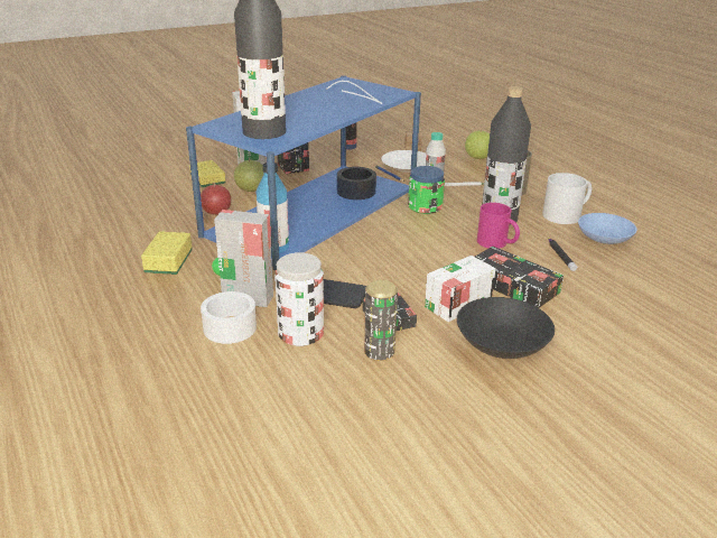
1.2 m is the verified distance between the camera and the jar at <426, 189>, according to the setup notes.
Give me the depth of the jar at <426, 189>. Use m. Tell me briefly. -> You said it's 1.2 m.
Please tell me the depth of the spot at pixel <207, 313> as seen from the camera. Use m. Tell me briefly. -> Depth: 0.89 m.
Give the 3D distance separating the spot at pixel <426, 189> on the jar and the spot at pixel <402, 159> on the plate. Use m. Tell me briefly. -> It comes to 0.26 m.
